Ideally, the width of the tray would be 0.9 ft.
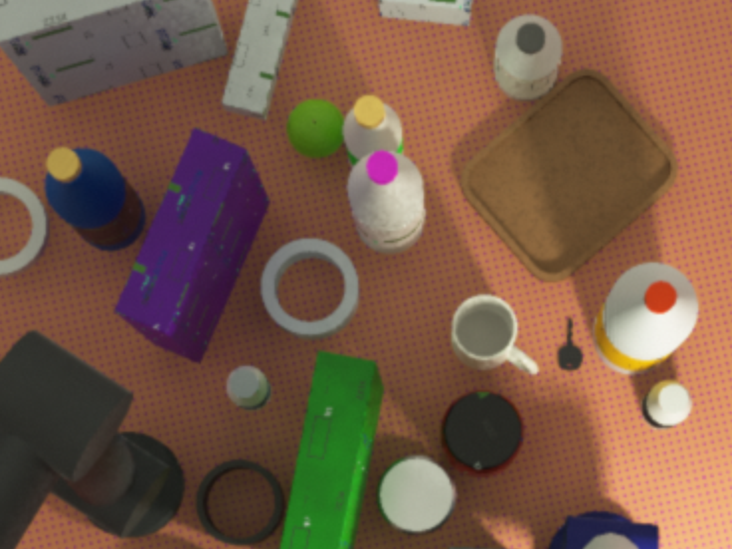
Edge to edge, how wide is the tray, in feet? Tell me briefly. The width across the tray works out to 0.7 ft.
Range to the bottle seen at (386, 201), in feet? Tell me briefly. The bottle seen at (386, 201) sits 7 ft from the camera.
